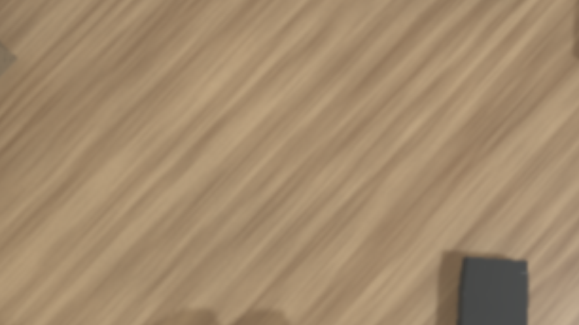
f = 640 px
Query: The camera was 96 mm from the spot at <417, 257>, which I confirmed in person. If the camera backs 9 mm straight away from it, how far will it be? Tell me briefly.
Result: That would be 105 mm.
